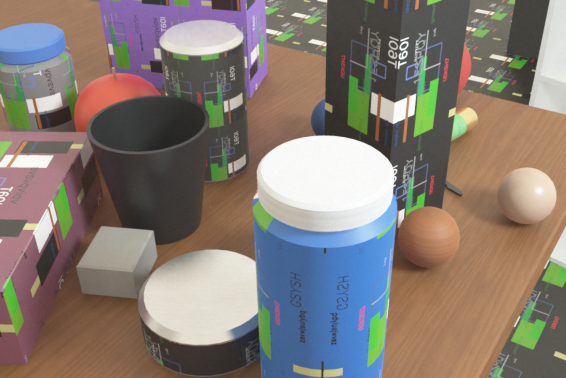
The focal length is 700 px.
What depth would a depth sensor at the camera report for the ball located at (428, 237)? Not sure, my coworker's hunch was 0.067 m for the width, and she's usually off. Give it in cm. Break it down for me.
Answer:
True size ≈ 4.2 cm
Edge pixels: (406, 215), (450, 258)
Size in pixels = sqrt((450 - 406)^2 + (258 - 215)^2) = 62 px
Distance from the camera = focal length * true size / size in pixels = 700 * 4.2 / 62 = 47.4 cm
